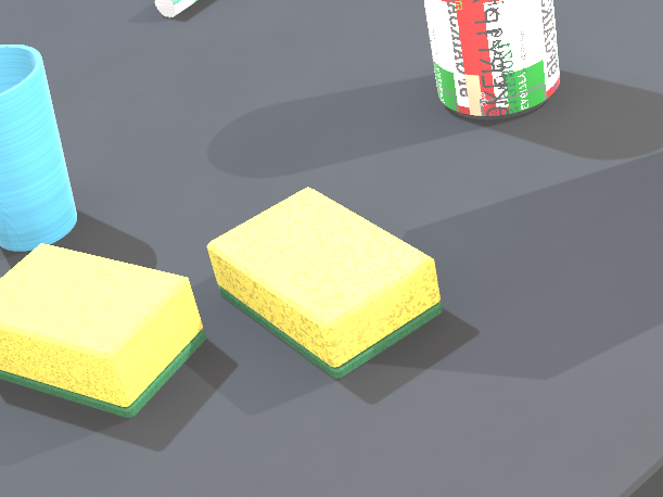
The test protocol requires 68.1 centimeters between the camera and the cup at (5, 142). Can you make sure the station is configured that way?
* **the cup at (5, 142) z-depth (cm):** 70.6
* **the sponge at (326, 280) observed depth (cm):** 62.3
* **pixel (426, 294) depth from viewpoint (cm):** 62.8
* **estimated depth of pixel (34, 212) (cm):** 73.8
